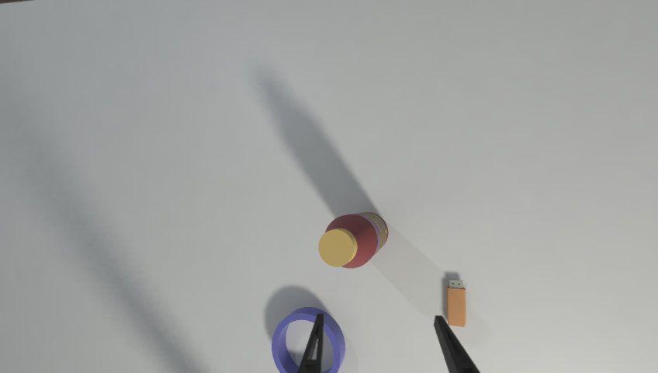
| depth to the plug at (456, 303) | 331mm |
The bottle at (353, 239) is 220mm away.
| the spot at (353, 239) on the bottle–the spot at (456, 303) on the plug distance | 159mm |
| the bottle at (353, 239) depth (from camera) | 220mm |
